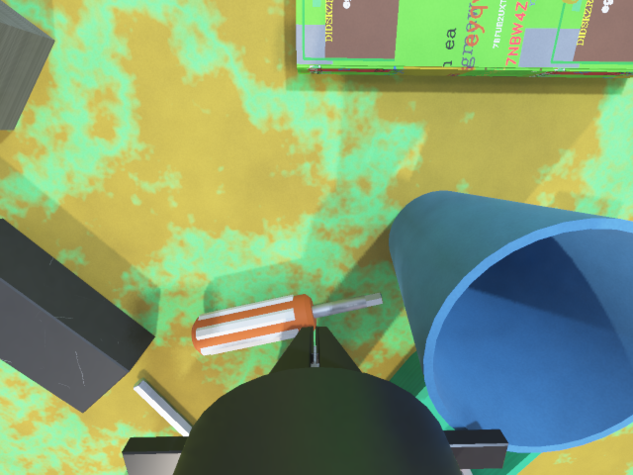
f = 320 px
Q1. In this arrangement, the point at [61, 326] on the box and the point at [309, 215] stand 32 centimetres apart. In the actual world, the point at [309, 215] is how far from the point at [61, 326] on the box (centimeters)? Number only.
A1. 32

